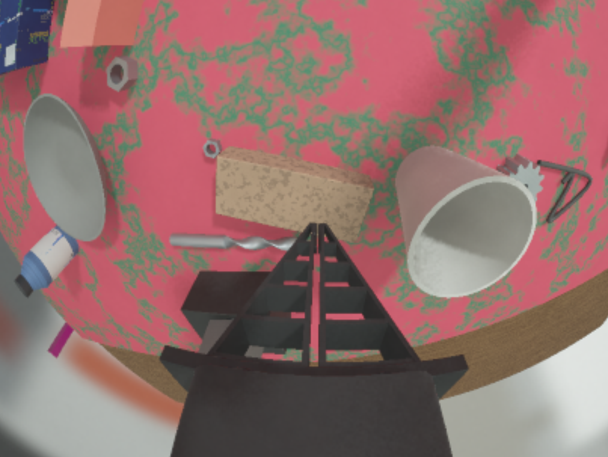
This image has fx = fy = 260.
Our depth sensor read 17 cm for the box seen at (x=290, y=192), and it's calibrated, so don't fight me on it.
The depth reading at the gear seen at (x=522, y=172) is 14.6 cm.
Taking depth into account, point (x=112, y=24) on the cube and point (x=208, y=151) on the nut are 12.9 cm apart.
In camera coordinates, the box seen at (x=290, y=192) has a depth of 17 cm.
